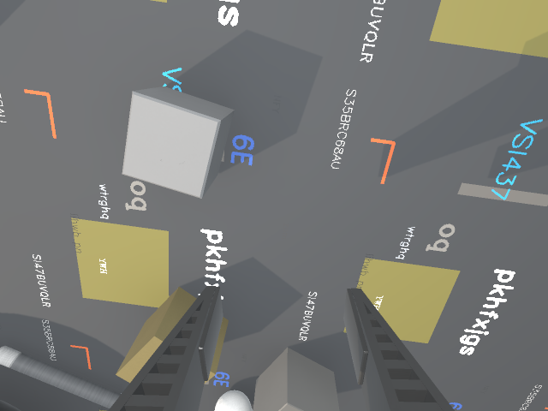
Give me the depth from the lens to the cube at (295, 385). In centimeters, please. 18
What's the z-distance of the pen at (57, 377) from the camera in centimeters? 21.1
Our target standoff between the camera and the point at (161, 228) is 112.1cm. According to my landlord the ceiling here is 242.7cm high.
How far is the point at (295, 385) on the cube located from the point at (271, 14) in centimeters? 18.9
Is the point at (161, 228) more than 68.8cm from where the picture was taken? No.
